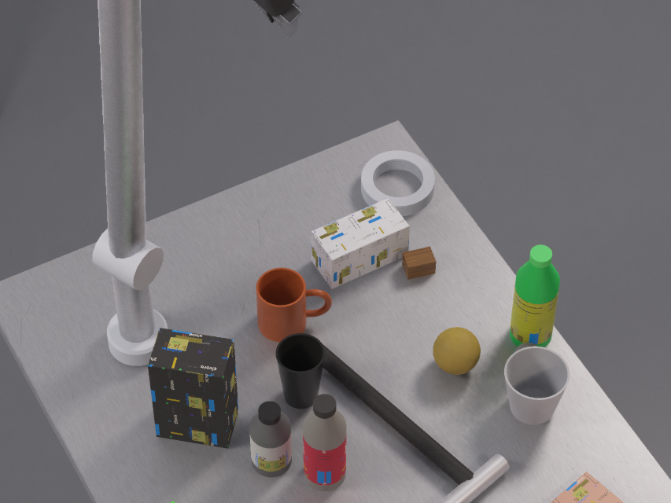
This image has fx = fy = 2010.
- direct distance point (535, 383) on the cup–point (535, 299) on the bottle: 0.4 feet.
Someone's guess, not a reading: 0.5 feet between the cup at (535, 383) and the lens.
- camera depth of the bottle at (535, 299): 9.1 feet.
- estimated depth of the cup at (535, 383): 9.2 feet.
